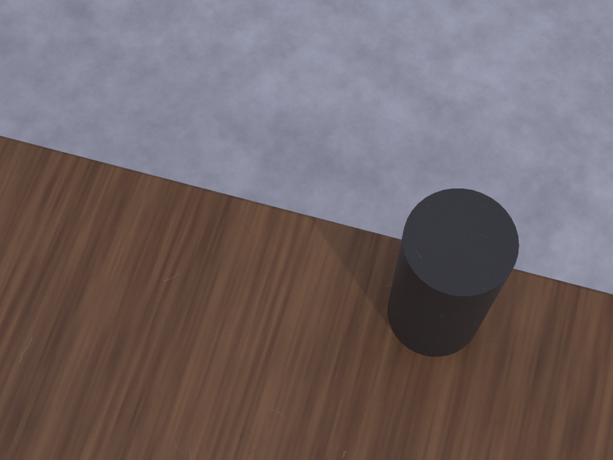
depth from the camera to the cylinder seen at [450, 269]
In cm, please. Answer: Approx. 31.8 cm
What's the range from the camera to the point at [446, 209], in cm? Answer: Approx. 32.7 cm
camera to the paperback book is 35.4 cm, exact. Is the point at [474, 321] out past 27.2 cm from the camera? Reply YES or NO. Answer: YES
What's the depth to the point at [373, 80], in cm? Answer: Approx. 142 cm
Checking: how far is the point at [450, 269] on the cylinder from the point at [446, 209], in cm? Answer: Approx. 2.3 cm
